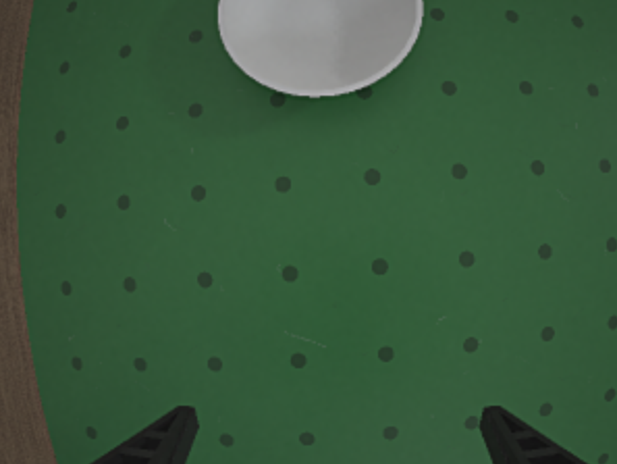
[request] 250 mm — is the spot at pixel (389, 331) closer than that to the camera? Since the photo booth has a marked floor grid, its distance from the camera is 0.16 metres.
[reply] Yes.
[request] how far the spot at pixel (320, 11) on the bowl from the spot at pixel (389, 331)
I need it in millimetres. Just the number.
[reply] 129
